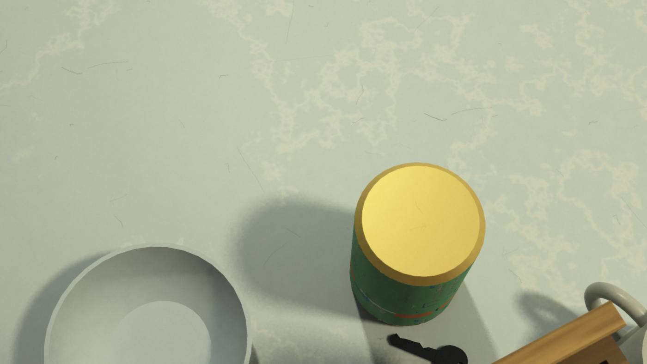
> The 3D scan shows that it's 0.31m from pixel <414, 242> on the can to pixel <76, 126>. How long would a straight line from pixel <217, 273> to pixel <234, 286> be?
A string stretched from pixel <217, 273> to pixel <234, 286> would measure 0.017m.
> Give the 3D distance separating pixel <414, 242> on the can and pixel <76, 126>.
The direct distance between pixel <414, 242> on the can and pixel <76, 126> works out to 0.31m.
